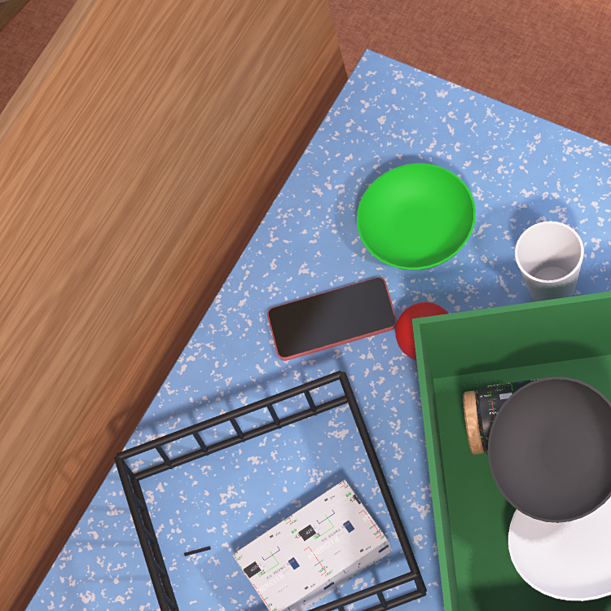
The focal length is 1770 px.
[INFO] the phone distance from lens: 2.29 m.
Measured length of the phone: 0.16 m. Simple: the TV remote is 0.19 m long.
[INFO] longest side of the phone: 0.16 m.
